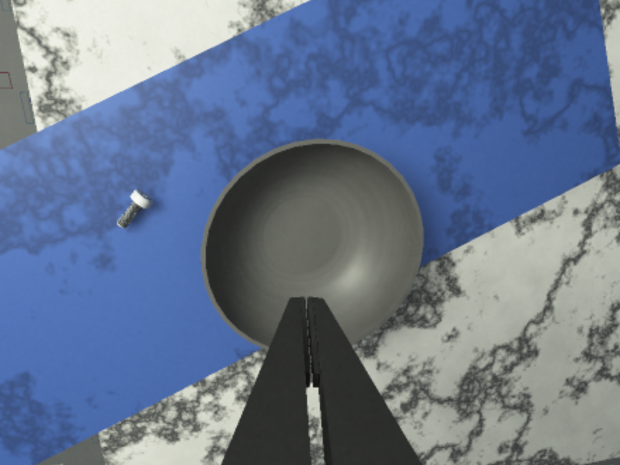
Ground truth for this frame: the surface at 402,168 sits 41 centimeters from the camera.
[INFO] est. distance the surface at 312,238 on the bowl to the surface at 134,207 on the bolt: 17 centimeters
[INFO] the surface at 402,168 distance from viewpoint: 41 centimeters
